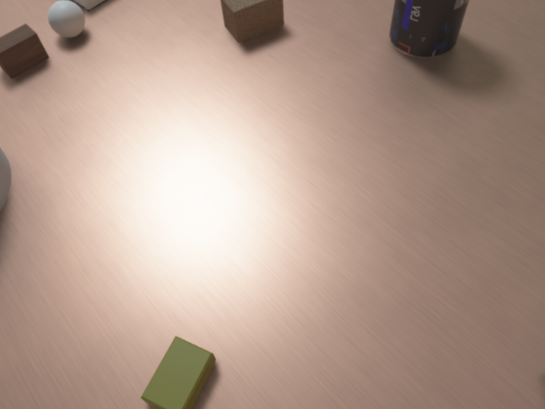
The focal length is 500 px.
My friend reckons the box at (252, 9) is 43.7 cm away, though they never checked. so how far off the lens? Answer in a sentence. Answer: The depth is 56.5 cm.
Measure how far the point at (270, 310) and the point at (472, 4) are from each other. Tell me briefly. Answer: About 44.9 cm.
